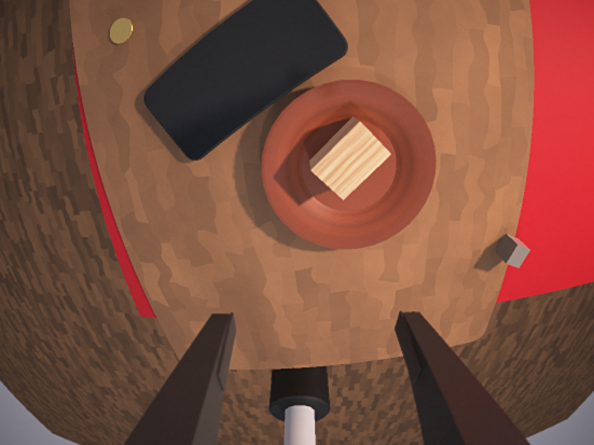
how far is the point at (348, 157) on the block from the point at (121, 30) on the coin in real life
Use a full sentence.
Going straight from the point at (121, 30) on the coin to the point at (348, 157) on the block covers 0.216 meters.
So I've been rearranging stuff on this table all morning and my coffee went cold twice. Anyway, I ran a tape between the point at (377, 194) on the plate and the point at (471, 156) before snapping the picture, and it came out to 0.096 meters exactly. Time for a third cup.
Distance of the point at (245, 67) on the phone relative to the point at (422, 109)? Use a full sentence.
The 3D distance between the point at (245, 67) on the phone and the point at (422, 109) comes to 0.143 meters.
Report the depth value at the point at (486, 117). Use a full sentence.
The range from the camera to the point at (486, 117) is 0.222 meters.
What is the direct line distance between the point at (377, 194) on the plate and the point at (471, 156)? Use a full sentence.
The 3D distance between the point at (377, 194) on the plate and the point at (471, 156) comes to 0.096 meters.
